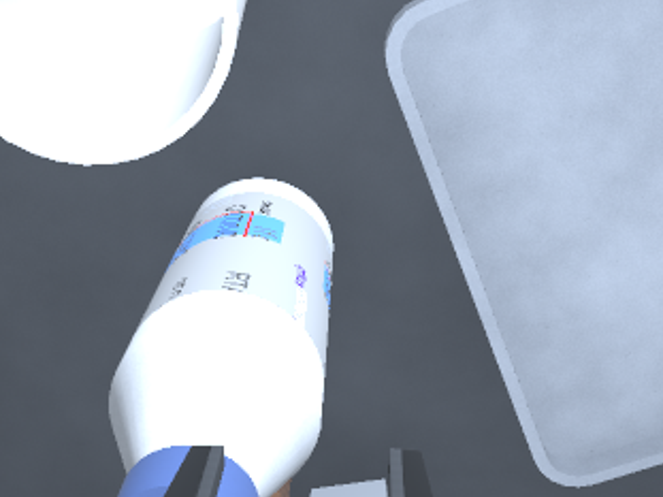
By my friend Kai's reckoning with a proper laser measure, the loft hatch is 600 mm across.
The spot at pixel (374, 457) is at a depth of 353 mm.
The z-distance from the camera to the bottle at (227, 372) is 199 mm.
